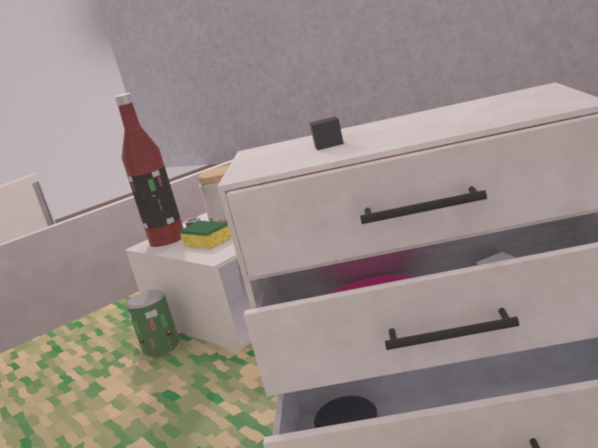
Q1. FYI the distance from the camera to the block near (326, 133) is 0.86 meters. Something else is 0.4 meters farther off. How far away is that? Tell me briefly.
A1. That would be 1.26 meters.

